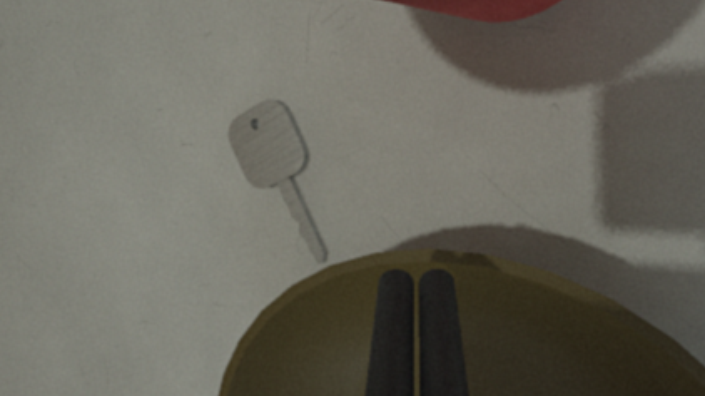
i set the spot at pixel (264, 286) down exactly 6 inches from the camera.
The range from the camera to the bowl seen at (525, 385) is 4 inches.
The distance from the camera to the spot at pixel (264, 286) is 6 inches.
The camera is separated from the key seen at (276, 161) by 5 inches.
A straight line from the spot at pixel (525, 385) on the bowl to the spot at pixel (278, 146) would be 4 inches long.
